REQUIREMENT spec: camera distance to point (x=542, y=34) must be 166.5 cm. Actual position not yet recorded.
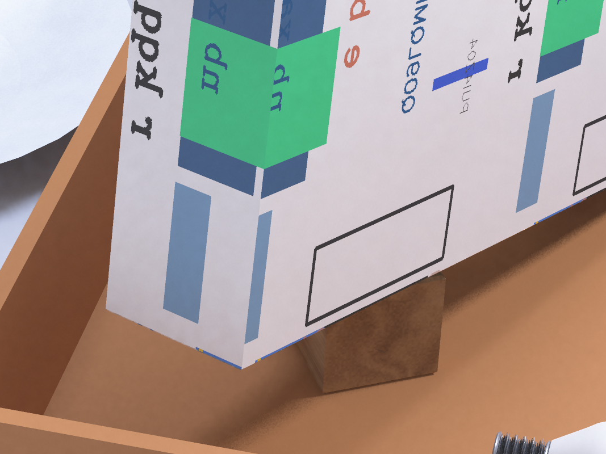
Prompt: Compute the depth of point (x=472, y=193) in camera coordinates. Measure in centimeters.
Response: approx. 85.8 cm

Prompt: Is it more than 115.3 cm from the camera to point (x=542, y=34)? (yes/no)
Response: no

